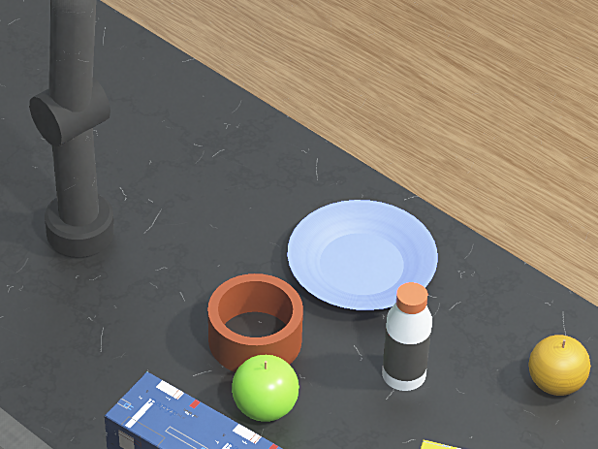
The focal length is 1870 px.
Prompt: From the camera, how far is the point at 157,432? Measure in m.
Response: Roughly 1.57 metres from the viewpoint.

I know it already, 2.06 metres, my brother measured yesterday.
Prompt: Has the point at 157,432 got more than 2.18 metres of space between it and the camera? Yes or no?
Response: no

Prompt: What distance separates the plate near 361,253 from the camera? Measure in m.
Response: The camera is 2.63 metres from the plate near 361,253.

